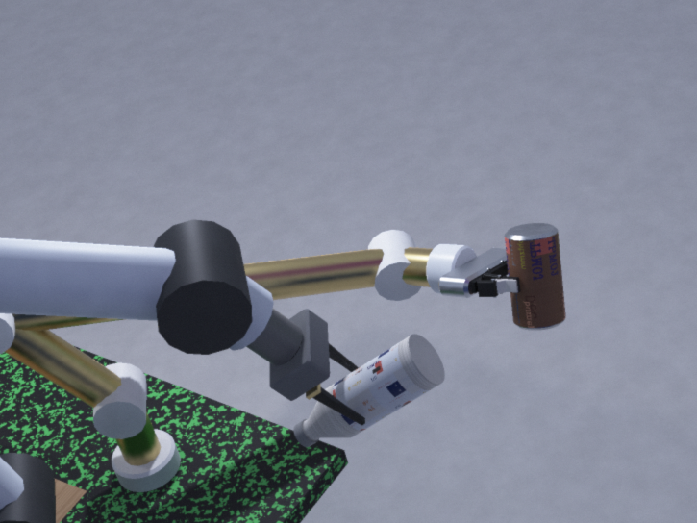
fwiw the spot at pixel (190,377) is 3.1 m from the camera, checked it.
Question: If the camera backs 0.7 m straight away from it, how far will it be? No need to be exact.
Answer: It works out to 3.8 m.

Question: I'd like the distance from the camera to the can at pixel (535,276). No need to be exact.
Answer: 1.7 m from the camera.

